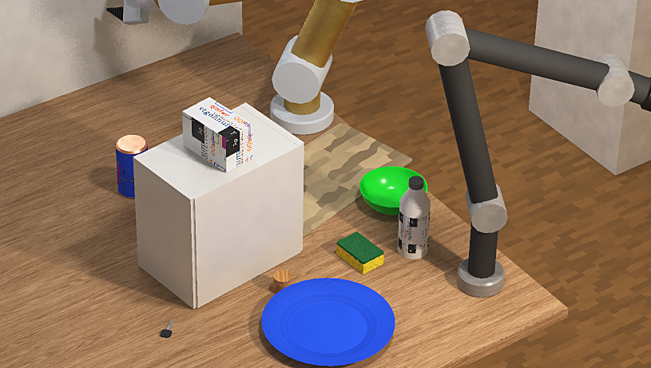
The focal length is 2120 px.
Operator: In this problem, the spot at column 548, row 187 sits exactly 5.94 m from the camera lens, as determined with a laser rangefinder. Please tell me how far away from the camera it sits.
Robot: It's 5.94 m.
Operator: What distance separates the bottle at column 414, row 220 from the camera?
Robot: 4.23 m from the camera.
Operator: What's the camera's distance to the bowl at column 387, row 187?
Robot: 4.46 m from the camera.
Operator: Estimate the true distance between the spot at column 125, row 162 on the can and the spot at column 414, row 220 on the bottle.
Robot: 0.62 m
